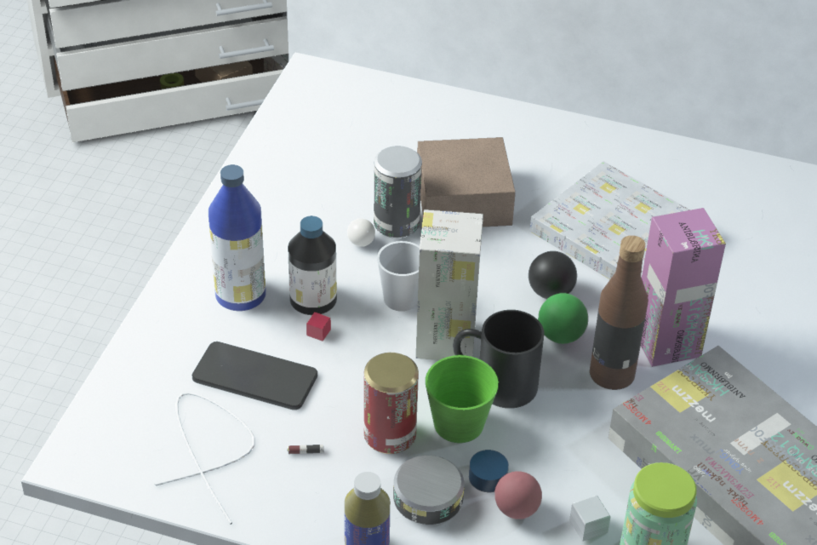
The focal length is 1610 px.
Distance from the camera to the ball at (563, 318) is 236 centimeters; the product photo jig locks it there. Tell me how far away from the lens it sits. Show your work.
Distance from the camera = 236.0 cm (from the question)
No estimate is needed, so the answer is 236.0 cm.
